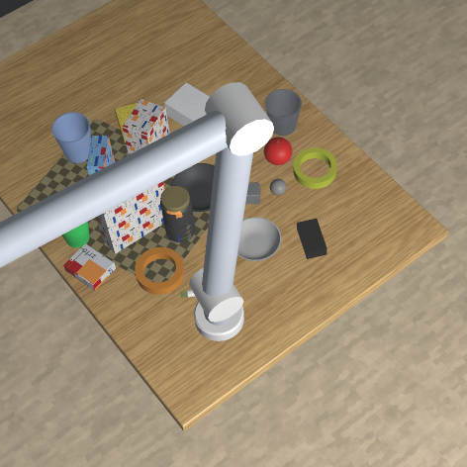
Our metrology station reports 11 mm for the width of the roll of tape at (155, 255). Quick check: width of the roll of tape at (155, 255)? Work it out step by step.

11 mm can't be right, so I'll go by the picture.
Depth ≈ 219.8 cm
Opposite edges: (137, 276), (183, 264)
Span in the image = √((183 − 137)² + (276 − 264)²) = 48 px
Focal length ≈ 980 px
True span = depth × span in the image / focal length = 219.8 × 48 / 980 = 10.8 cm
